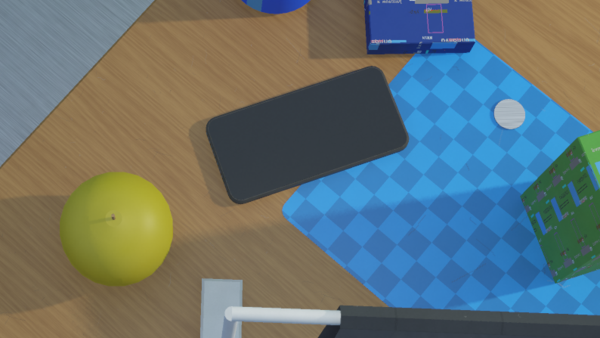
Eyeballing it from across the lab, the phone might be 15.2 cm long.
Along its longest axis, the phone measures 14.5 cm.
